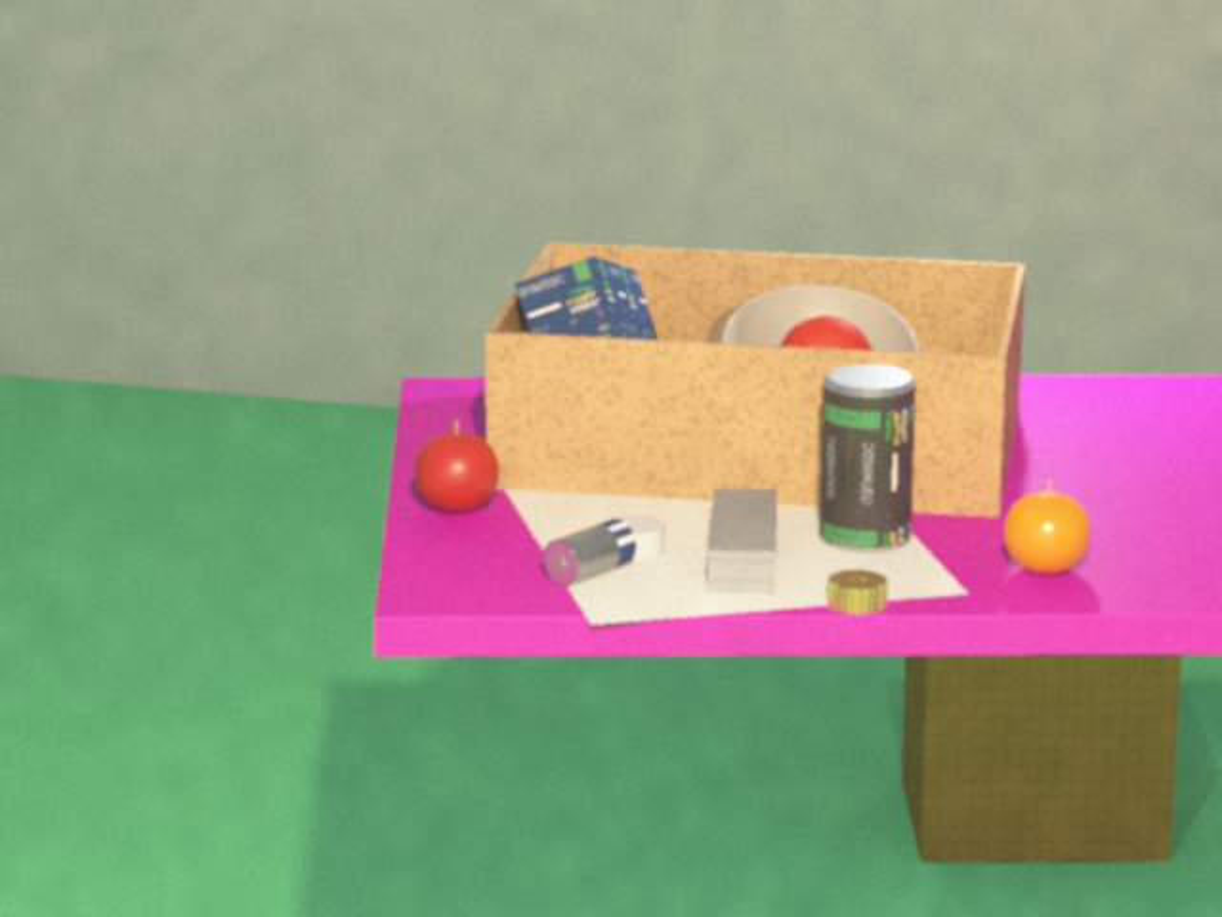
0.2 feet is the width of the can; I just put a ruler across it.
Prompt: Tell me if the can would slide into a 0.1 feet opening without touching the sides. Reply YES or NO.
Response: NO

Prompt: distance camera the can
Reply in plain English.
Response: The camera is separated from the can by 8.1 feet.

